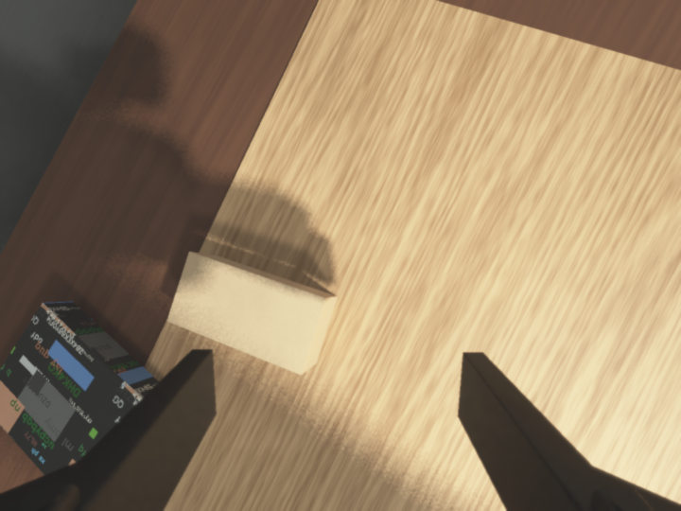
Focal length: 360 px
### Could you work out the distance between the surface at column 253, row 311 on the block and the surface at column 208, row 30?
18.4 cm.

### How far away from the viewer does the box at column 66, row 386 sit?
20.3 cm.

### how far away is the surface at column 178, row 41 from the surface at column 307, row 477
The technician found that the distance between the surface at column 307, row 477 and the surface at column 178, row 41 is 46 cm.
46 cm.

